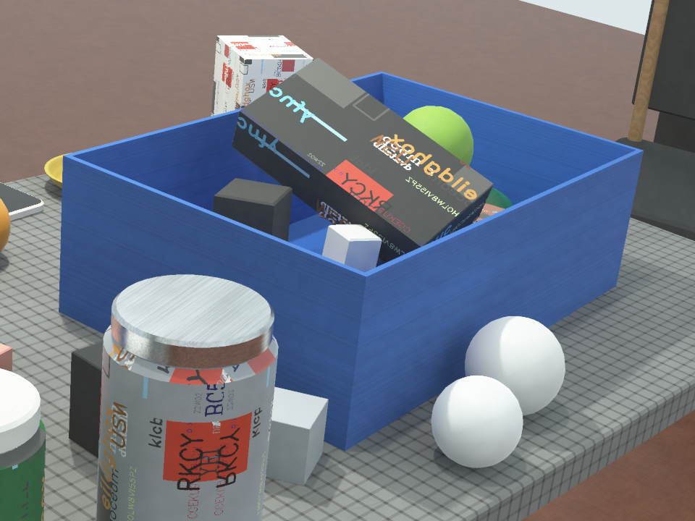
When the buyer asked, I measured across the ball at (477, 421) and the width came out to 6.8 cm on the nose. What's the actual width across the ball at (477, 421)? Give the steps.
Real size = 6.8 cm, as given
There's nothing to calculate: the width is 6.8 cm.
